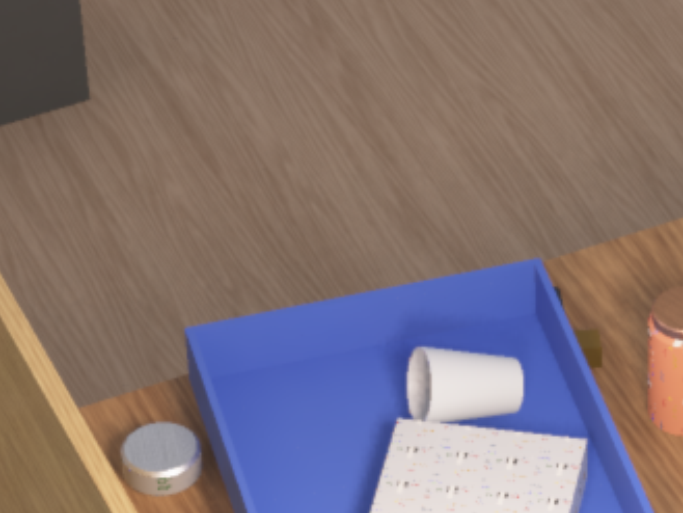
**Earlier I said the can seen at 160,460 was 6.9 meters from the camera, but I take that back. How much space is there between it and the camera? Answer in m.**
4.58 meters

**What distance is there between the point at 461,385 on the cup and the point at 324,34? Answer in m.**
1.92 meters

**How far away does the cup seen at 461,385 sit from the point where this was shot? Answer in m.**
4.56 meters

